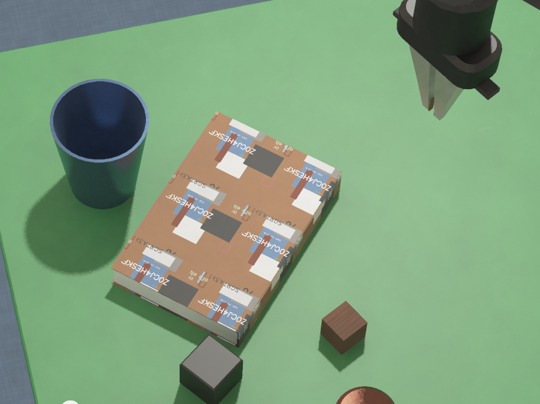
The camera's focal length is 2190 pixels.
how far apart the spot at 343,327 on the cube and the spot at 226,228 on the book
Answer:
About 0.15 m
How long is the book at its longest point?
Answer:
About 0.2 m
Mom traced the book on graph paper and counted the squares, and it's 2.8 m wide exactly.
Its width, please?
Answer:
About 0.14 m, going by the photo. Is 2.8 m a typo?
